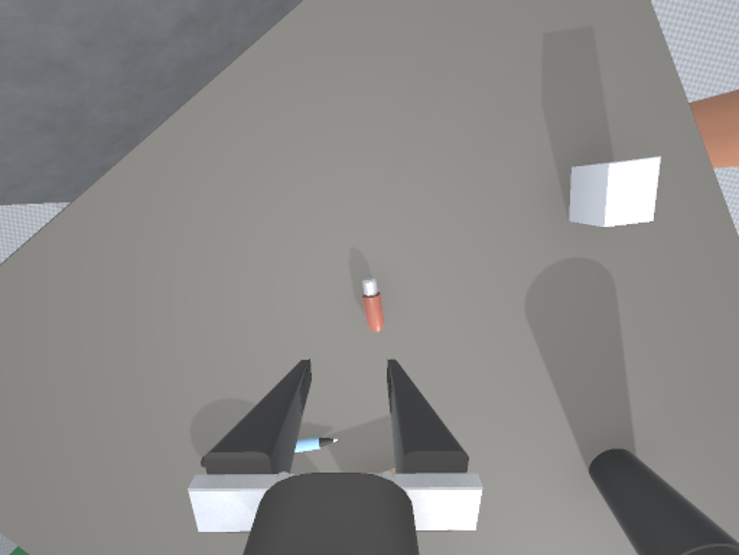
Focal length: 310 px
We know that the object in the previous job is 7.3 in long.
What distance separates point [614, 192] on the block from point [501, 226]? about 2.9 in
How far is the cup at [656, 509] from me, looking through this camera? about 10 in
